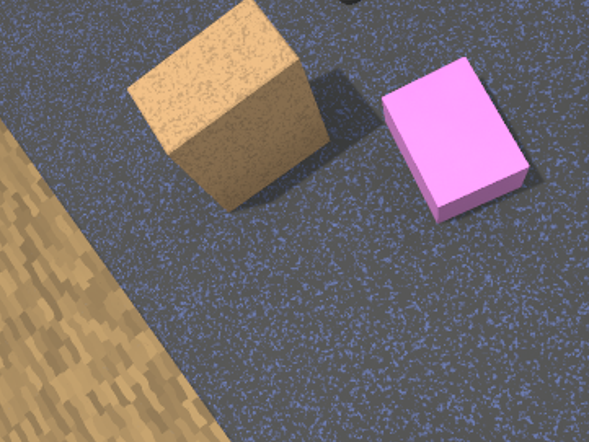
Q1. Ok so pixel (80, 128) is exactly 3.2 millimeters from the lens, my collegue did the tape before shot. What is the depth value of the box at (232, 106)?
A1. 223 millimeters

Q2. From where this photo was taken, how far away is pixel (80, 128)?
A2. I think there's been a mix-up: it looks like 328 millimeters, not 3.2 millimeters.

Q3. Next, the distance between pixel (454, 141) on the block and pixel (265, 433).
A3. 153 millimeters

